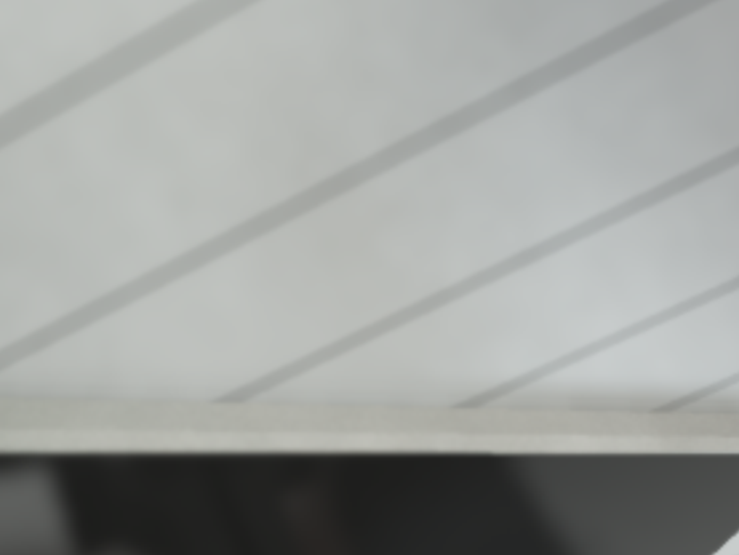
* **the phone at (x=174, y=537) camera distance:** 9.4 centimeters
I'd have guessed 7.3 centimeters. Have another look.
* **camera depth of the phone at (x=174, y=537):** 9.4 centimeters
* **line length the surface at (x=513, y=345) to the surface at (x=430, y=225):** 2.6 centimeters
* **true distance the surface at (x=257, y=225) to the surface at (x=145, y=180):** 1.3 centimeters
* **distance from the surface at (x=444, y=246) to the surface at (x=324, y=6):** 3.2 centimeters
